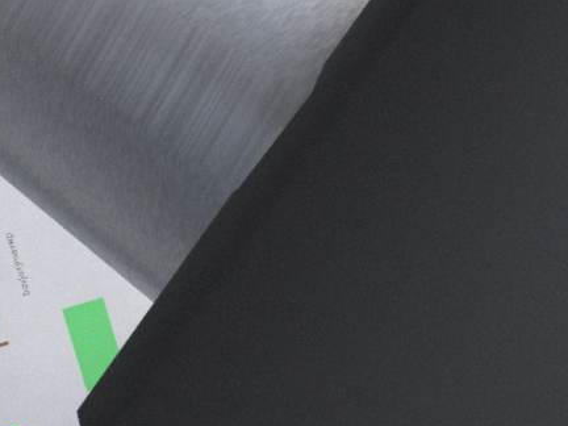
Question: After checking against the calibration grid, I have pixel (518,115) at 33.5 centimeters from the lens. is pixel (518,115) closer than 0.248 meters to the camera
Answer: nope

